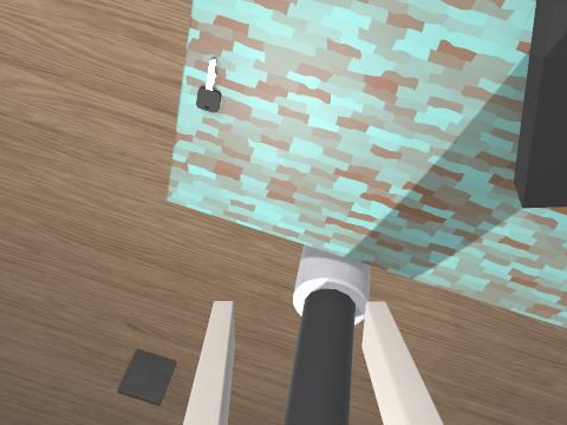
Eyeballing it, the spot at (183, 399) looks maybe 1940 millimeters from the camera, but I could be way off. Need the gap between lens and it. The spot at (183, 399) has a depth from the camera of 2399 millimeters.
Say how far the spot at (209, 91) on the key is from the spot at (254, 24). A string stretched from the spot at (209, 91) on the key to the spot at (254, 24) would measure 75 millimeters.
